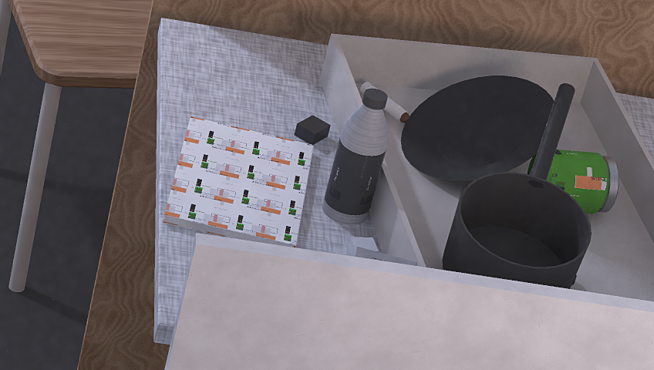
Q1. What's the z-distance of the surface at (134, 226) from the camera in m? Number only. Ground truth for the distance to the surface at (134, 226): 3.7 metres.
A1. 3.7

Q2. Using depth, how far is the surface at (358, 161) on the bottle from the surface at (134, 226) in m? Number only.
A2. 0.76

